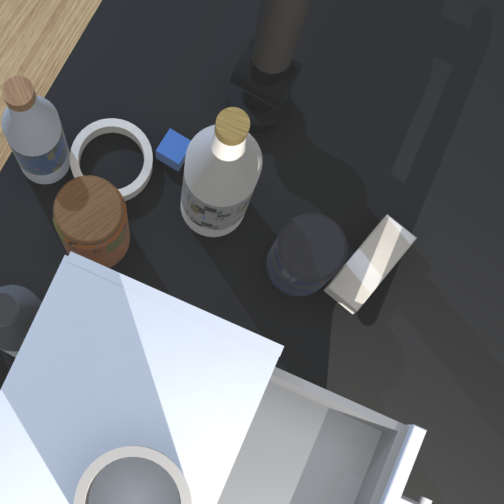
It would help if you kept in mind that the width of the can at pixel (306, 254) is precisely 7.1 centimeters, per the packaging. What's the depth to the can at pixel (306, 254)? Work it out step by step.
Actual size = 7.1 cm (your figure)
Endpoints: (282, 230), (330, 278)
Apparent size = sqrt((330 - 282)**2 + (278 - 230)**2) = 68 px
Focal length ~ 970 px
Depth = focal length * actual size / apparent size = 970 * 7.1 / 68 = 101.3 cm
